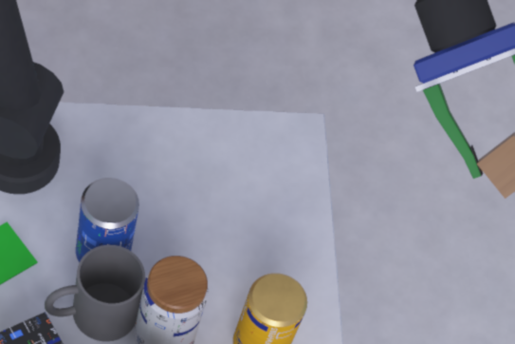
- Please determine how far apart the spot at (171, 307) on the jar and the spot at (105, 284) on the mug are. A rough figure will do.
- approx 0.2 metres
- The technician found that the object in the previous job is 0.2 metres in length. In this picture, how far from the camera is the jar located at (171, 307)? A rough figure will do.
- The camera is 1.5 metres from the jar located at (171, 307).
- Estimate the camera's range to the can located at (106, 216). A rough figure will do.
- 1.6 metres, roughly.
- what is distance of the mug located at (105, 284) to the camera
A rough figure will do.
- Its depth is about 1.7 metres.
